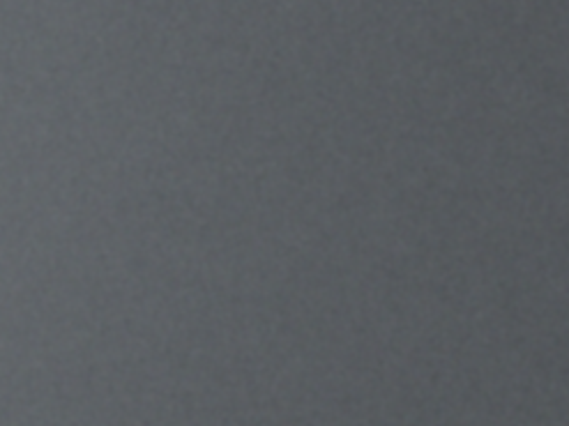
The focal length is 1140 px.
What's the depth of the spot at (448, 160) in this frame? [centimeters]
17.9
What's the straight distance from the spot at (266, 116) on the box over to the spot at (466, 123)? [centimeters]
3.1
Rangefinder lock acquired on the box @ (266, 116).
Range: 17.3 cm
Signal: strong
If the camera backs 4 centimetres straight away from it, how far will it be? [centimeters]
21.3
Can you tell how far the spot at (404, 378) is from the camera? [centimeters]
18.9
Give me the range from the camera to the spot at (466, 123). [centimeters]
17.3
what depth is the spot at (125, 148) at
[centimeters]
17.5
